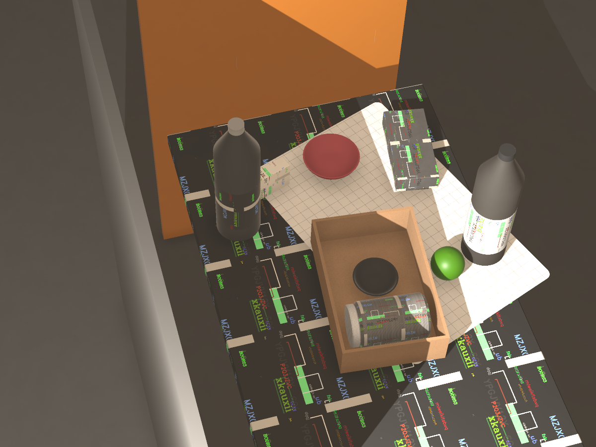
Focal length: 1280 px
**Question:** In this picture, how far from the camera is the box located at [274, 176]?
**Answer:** 255cm

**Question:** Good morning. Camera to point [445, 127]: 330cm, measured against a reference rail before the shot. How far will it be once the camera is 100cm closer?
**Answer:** 230cm

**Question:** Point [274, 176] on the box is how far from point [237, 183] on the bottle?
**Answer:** 18cm

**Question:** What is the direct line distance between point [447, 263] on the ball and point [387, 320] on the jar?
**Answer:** 18cm

